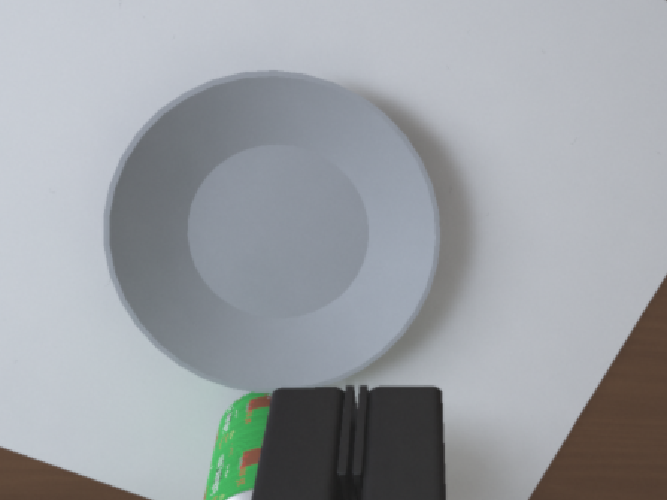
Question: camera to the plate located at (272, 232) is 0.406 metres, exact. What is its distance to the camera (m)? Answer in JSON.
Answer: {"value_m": 0.406}

